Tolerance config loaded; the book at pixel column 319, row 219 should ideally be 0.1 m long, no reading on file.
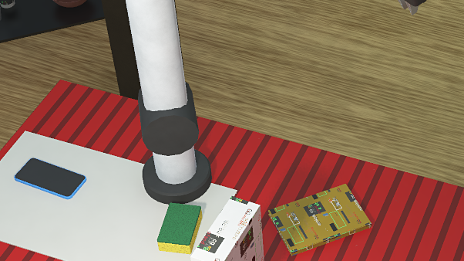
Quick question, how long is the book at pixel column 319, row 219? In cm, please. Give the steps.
Depth ≈ 208.3 cm
Edge pixels: (279, 233), (359, 204)
Span in pixels = √((359 − 279)² + (233 − 204)²) = 85 px
Focal length ≈ 1010 px
True span = depth × span in pixels ÷ focal length = 208.3 × 85 ÷ 1010 = 17.5 cm
